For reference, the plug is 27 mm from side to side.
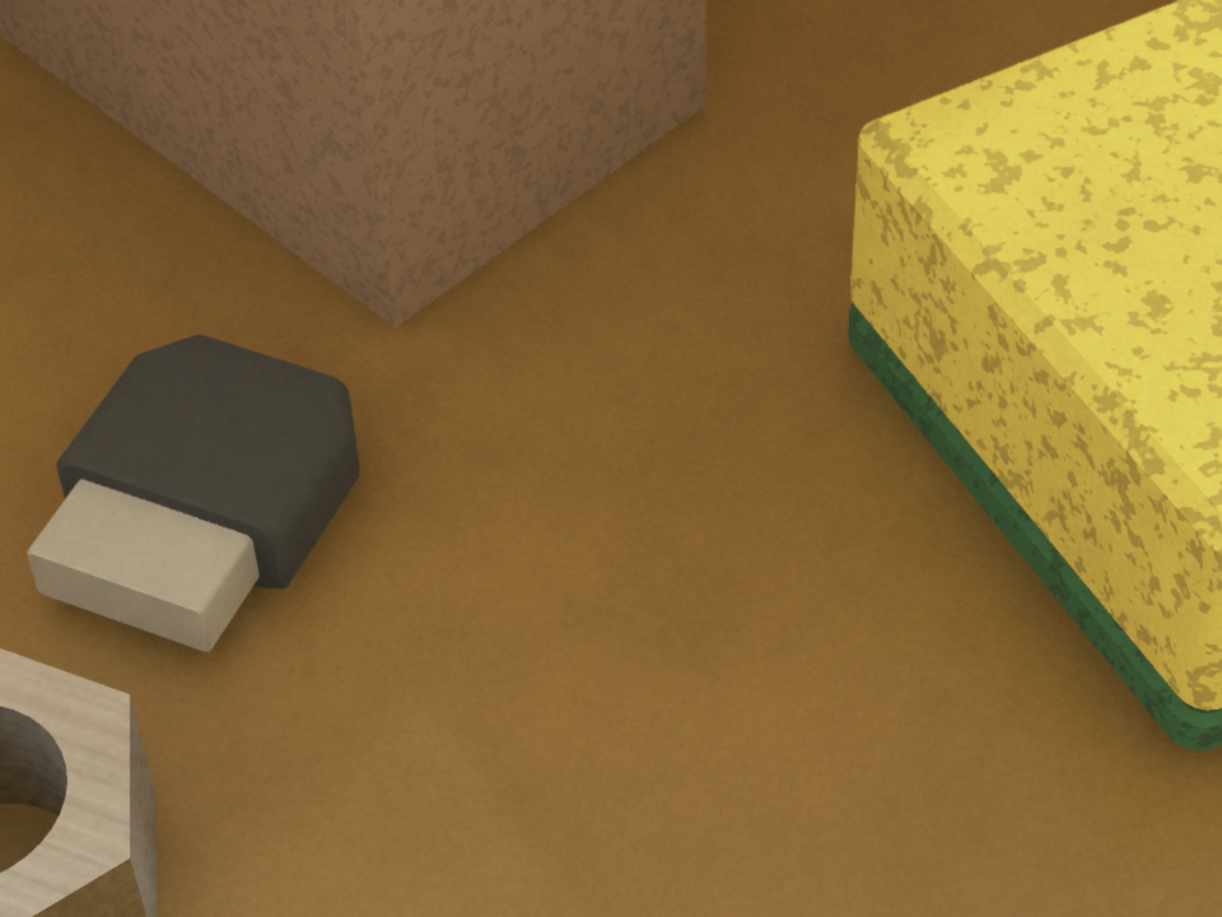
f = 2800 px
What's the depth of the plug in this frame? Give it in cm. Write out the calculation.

Real size = 2.7 cm (from the question)
Edges: (70, 443), (322, 533)
Apparent size = √((322 - 70)² + (533 - 443)²) = 268 px
Depth = focal length · real size / apparent size = 2800 · 2.7 / 268 = 28.2 cm
